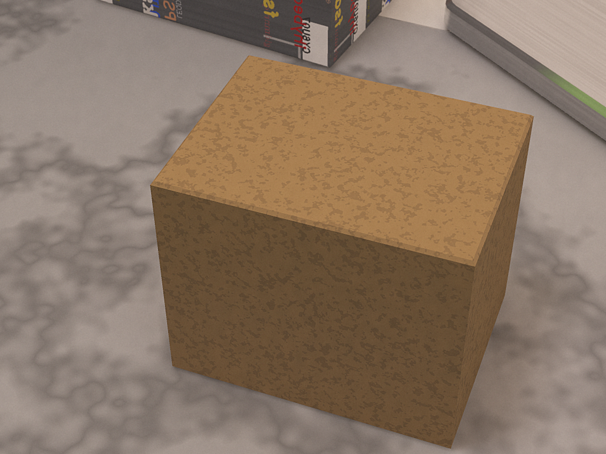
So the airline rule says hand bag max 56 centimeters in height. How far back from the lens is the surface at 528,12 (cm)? 41 centimeters
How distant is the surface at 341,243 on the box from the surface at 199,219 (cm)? 3.5 centimeters
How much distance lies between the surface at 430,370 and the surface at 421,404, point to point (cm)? 1.3 centimeters
